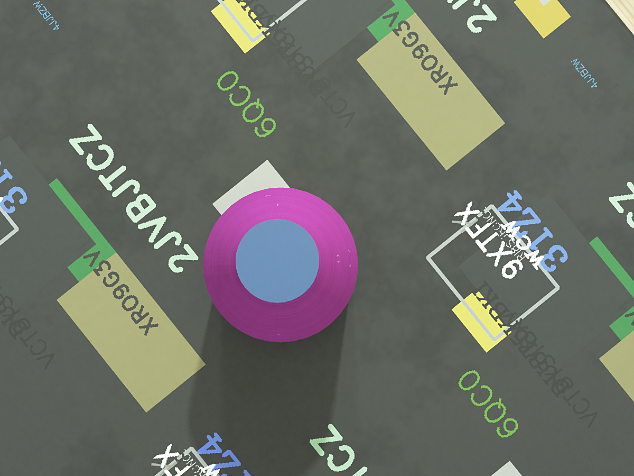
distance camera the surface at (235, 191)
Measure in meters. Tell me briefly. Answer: Around 0.709 m.
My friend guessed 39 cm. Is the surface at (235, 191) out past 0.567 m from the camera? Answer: yes
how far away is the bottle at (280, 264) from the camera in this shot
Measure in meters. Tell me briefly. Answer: Maybe 0.55 m.
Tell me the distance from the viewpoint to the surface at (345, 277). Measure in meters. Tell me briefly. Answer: Somewhere near 0.59 m.
